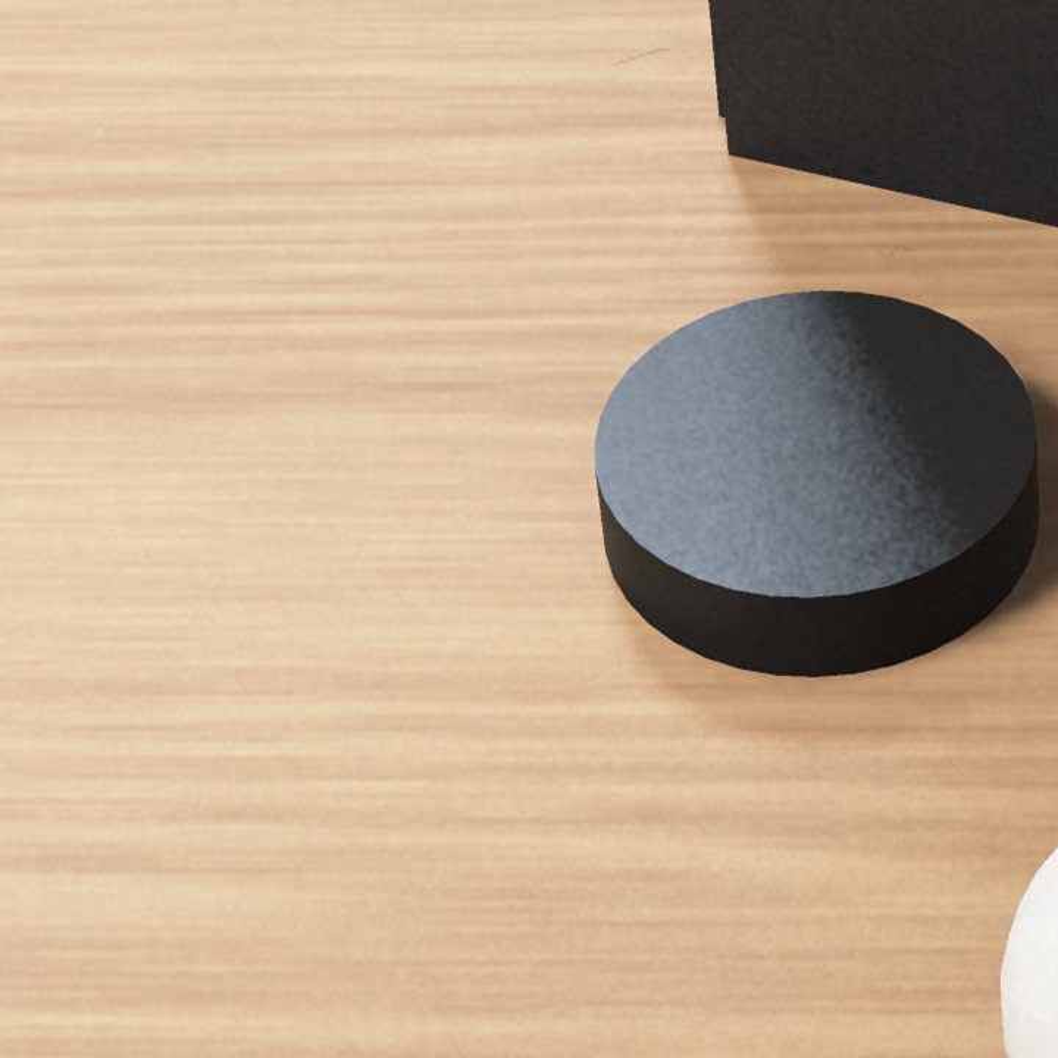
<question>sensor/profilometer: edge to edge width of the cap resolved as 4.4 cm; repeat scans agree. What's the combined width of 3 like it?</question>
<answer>13.2 cm</answer>
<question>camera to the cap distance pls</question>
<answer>50.1 cm</answer>
